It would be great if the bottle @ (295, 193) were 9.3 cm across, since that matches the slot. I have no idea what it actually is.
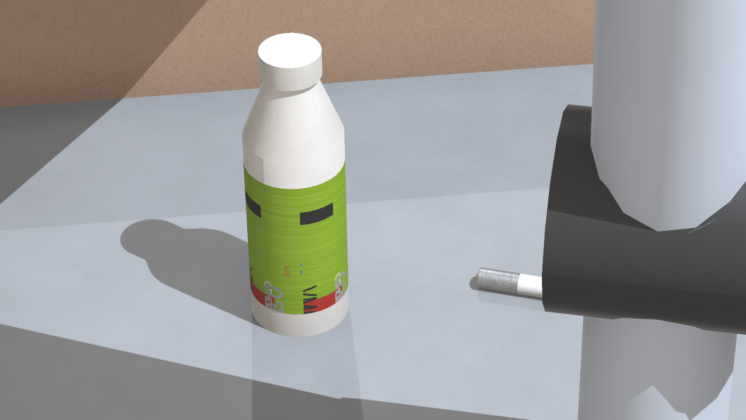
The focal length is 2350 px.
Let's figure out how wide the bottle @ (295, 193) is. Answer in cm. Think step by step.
Depth ≈ 114.0 cm
Edges: (244, 187), (345, 182)
Size in the image = √((345 - 244)² + (187 - 182)²) = 101 px
Physical size = depth · size in the image / focal length = 114.0 · 101 / 2350 = 4.9 cm
